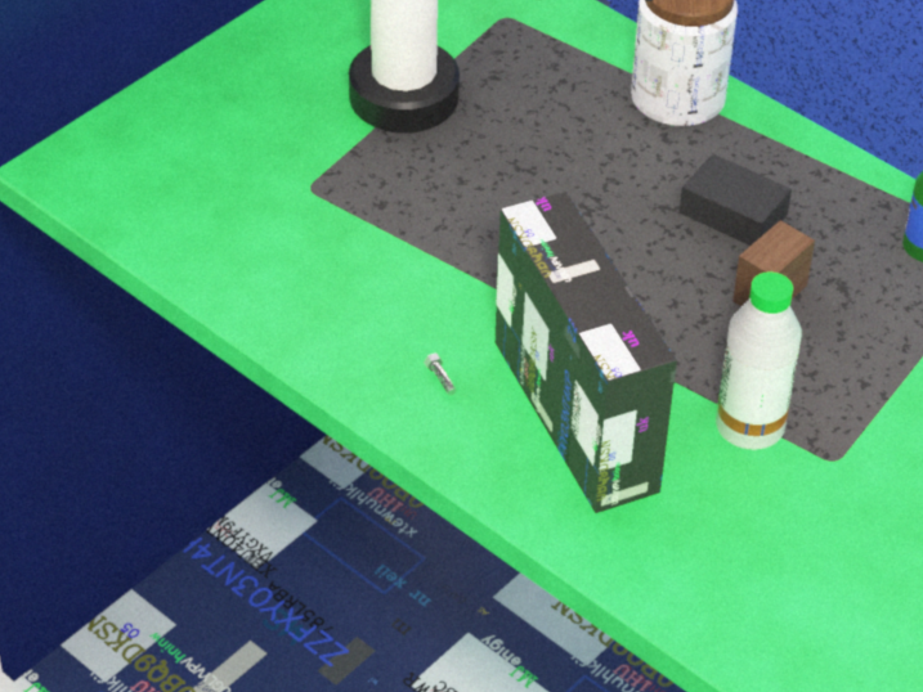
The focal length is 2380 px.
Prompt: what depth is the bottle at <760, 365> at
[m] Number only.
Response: 1.75

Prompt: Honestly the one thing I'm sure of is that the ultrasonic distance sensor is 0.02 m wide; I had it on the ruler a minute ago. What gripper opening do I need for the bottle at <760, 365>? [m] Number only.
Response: 0.05

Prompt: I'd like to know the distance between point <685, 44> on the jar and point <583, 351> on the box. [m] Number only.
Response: 0.41

